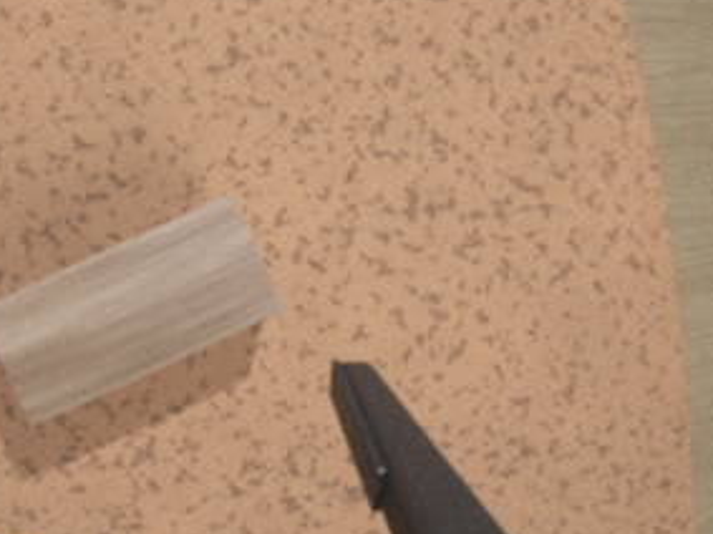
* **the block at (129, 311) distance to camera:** 21.2 centimeters
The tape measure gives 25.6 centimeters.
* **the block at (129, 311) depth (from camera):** 25.6 centimeters
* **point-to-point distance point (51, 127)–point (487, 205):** 17.7 centimeters
